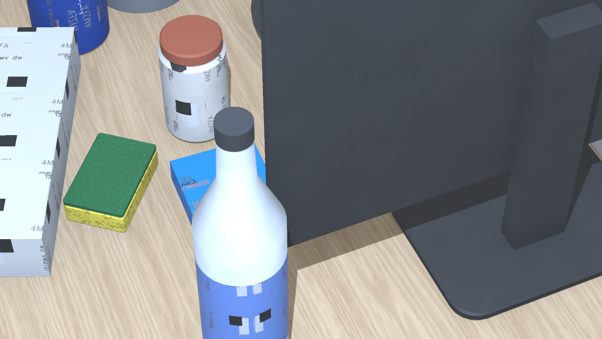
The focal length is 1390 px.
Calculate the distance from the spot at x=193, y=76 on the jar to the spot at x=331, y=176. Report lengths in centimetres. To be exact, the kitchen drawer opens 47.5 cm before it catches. About 24.2 centimeters.
